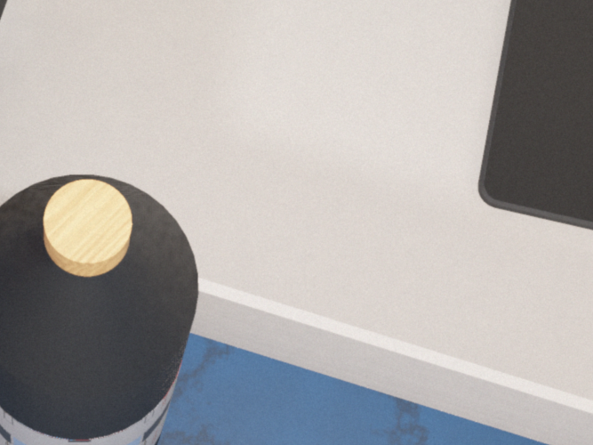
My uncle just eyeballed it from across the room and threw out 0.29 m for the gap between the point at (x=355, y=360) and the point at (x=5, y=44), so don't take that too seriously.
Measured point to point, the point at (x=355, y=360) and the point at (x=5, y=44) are 0.25 m apart.
